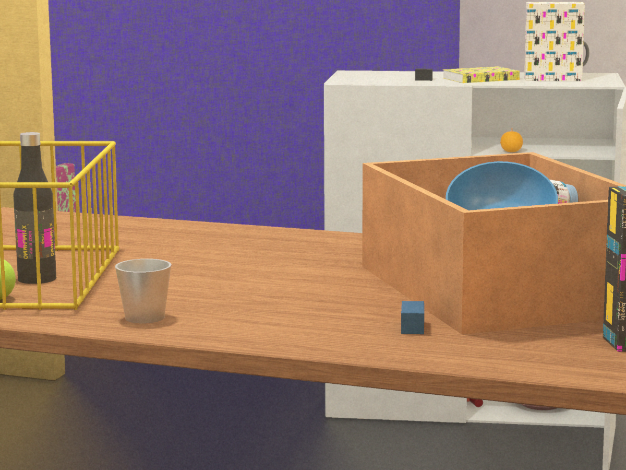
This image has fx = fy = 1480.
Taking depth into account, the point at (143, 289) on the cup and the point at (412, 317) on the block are 38 cm apart.
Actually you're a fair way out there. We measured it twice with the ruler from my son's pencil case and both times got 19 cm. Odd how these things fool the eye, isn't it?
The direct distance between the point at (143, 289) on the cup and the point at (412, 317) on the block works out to 19 cm.
